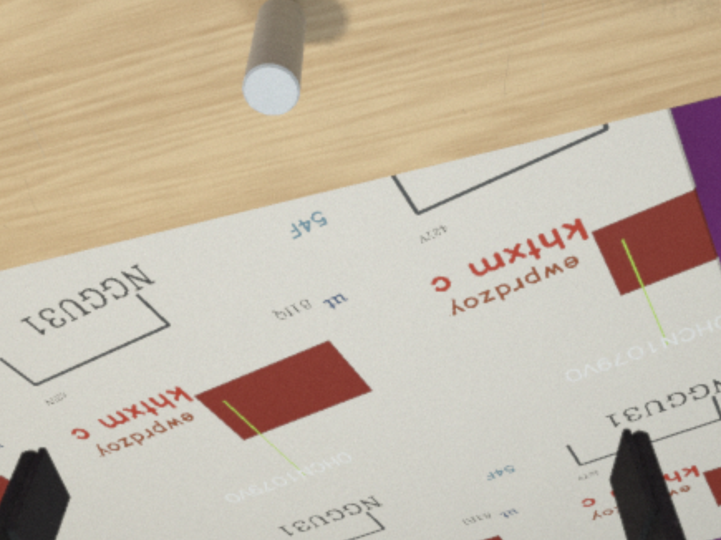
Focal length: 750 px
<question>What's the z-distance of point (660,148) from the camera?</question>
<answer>430 mm</answer>
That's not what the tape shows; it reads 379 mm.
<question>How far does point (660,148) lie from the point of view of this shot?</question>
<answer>379 mm</answer>
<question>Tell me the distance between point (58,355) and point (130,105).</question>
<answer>190 mm</answer>
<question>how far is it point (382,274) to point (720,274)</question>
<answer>200 mm</answer>
